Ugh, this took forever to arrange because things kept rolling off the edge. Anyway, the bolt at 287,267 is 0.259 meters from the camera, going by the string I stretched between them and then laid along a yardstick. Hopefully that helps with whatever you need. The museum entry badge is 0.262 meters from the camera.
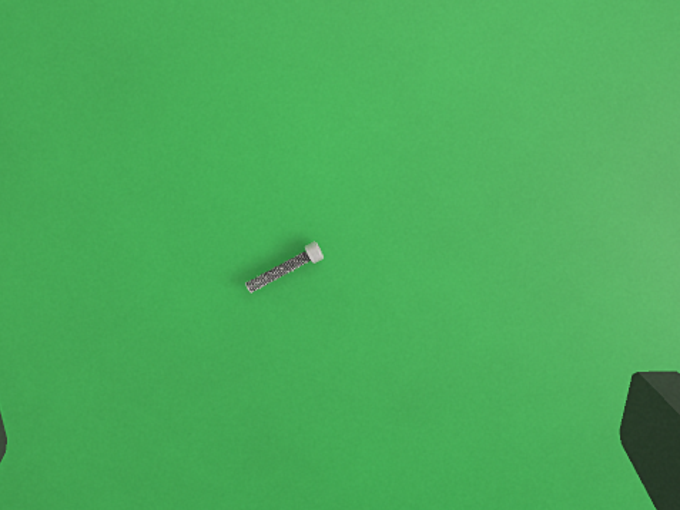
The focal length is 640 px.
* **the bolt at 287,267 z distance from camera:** 0.259 meters
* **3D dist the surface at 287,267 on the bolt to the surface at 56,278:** 0.095 meters
